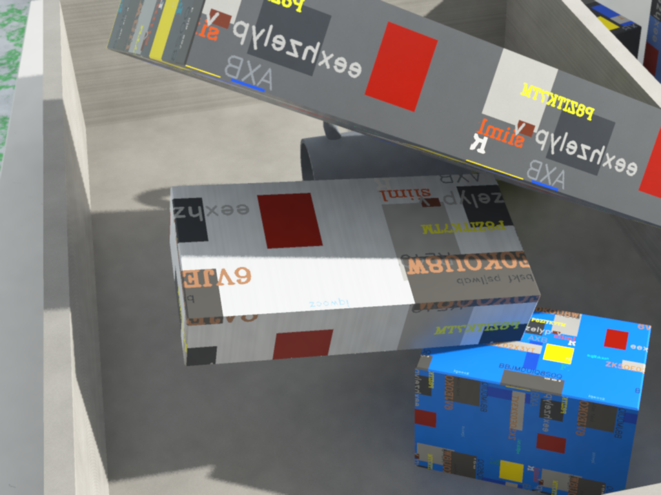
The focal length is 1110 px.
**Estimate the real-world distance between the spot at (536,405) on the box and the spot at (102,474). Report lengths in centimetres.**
23.6

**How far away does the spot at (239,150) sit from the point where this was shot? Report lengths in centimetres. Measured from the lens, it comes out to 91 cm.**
91

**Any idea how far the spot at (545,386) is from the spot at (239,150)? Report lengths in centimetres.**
41.8

